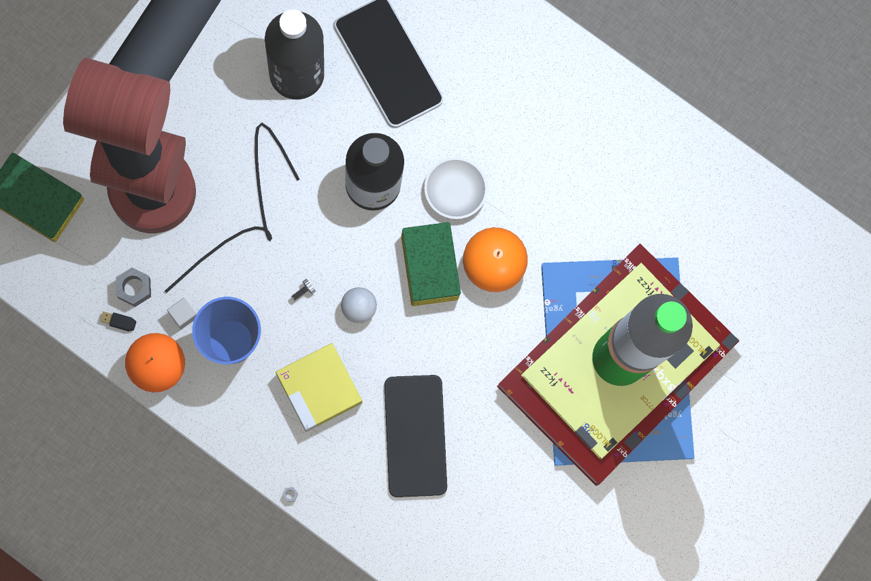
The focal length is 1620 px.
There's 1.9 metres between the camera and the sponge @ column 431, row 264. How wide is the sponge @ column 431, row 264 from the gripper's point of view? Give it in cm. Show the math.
Depth = 190.0 cm (as stated)
Opposite edges: (405, 267), (455, 260)
Apparent size = √((455 - 405)² + (267 - 260)²) = 50 px
Actual size = depth · apparent size / focal length = 190.0 · 50 / 1620 = 5.9 cm
